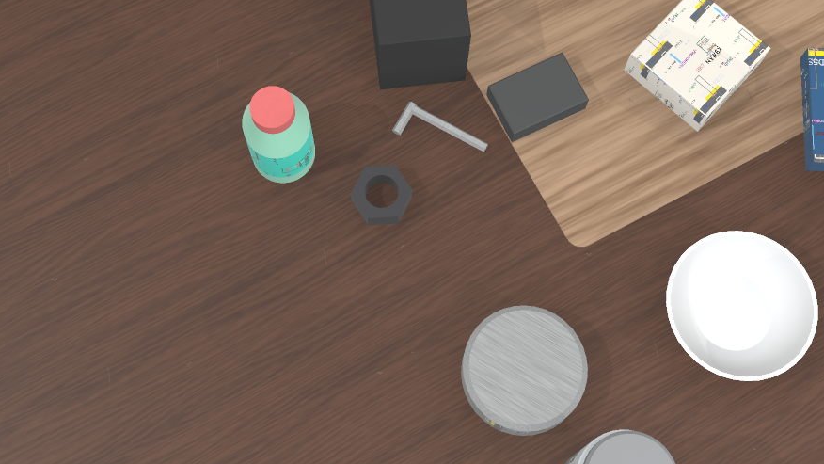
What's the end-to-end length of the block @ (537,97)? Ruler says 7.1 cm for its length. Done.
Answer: 7.1 cm.
